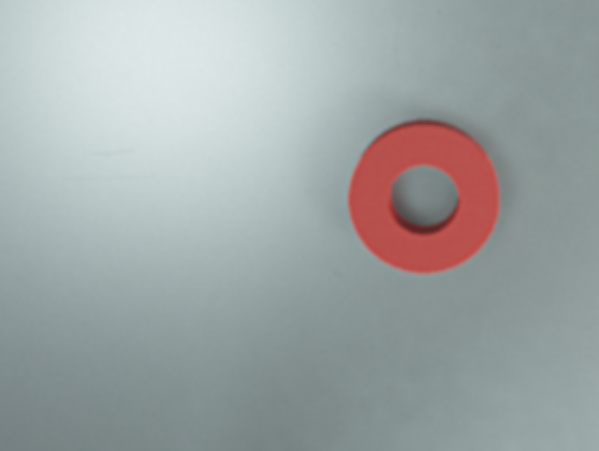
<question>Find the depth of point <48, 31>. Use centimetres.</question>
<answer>48</answer>
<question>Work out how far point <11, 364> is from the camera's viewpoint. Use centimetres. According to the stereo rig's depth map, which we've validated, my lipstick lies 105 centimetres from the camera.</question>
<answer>52</answer>
